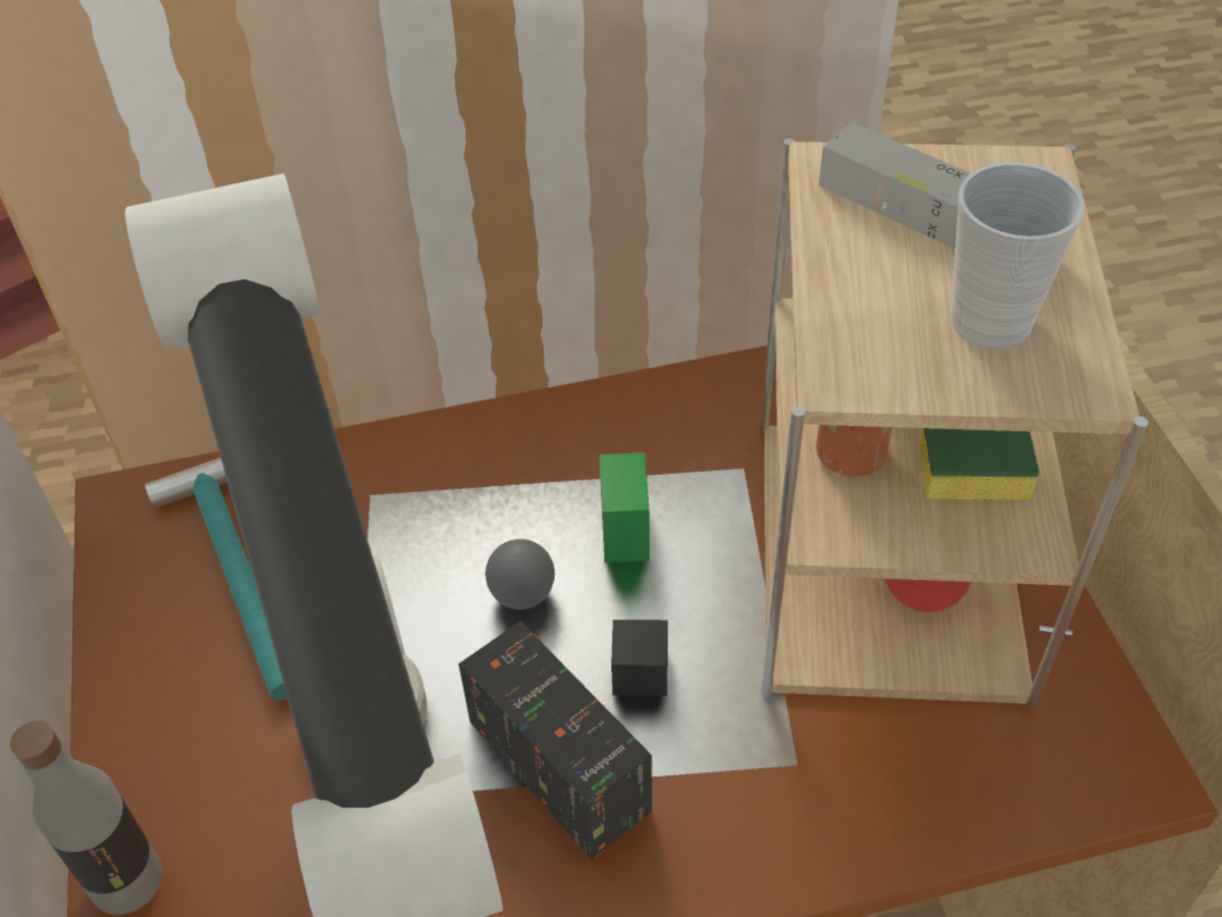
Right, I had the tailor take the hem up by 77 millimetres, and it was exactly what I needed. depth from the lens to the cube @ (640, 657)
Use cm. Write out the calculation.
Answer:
Physical size ≈ 5.0 cm
Edges: (611, 657), (667, 657)
Size in the image = 667 - 611 = 56 px
Focal length ≈ 1370 px
Distance = focal length * physical size / size in the image = 1370 * 5.0 / 56 = 122.3 cm
